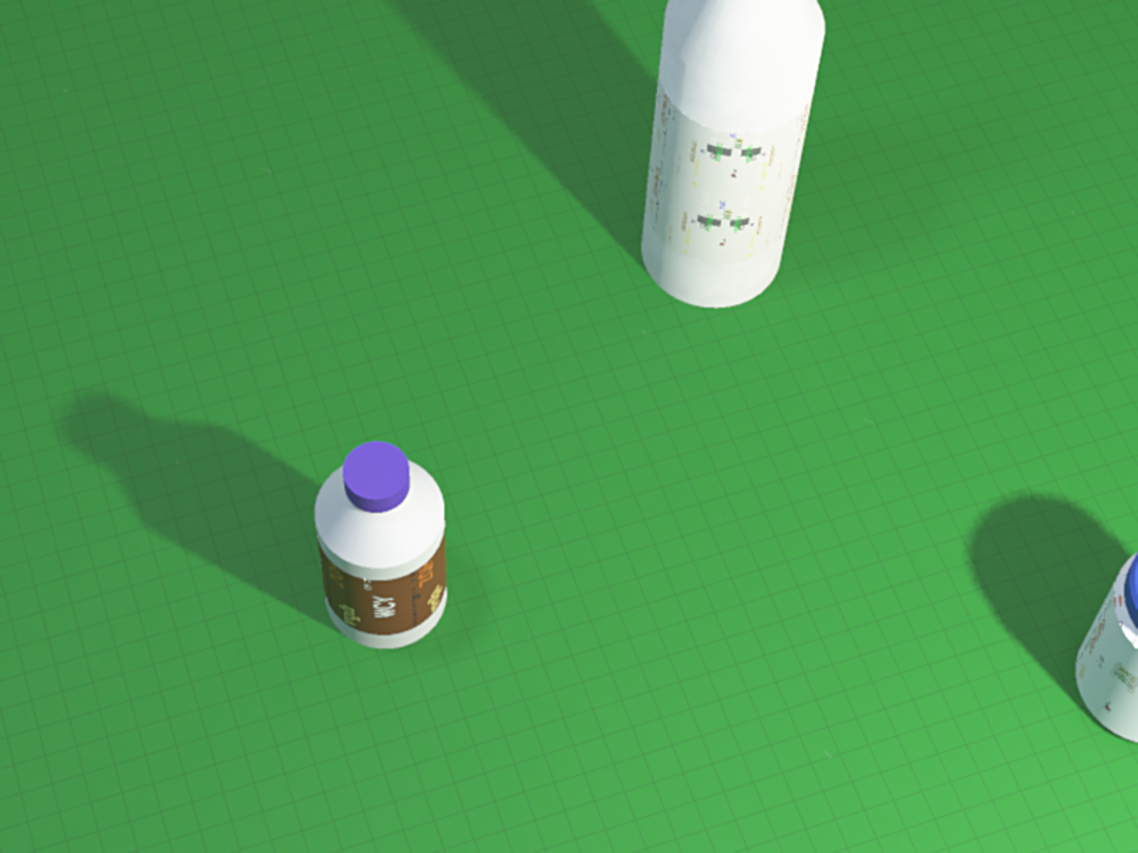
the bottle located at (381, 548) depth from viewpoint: 41 inches
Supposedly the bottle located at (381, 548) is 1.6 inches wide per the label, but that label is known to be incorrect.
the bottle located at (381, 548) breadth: 2.3 inches
